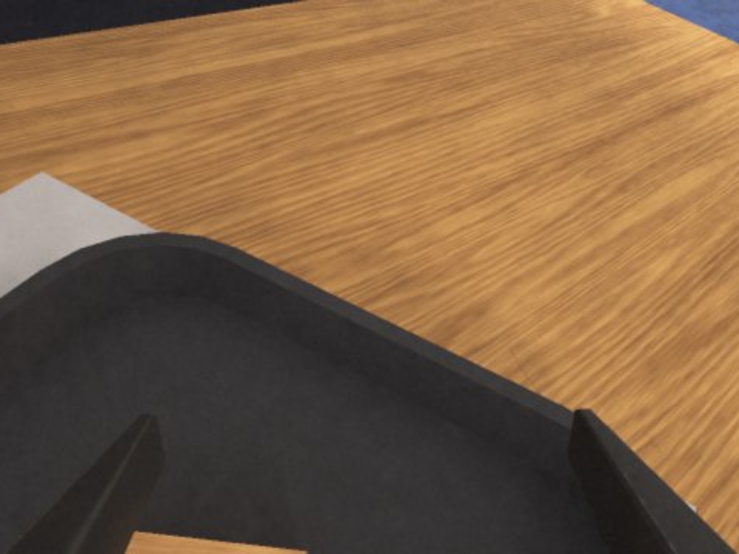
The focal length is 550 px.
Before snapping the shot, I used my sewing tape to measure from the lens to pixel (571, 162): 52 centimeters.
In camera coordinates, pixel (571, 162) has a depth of 52 centimeters.
